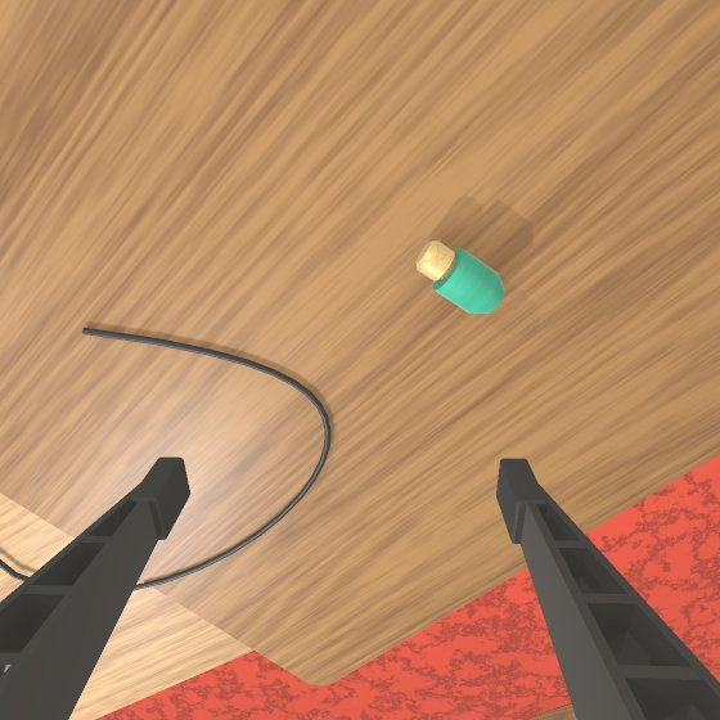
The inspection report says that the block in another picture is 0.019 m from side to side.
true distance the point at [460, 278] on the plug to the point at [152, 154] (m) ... 0.147
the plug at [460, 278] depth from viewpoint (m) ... 0.209
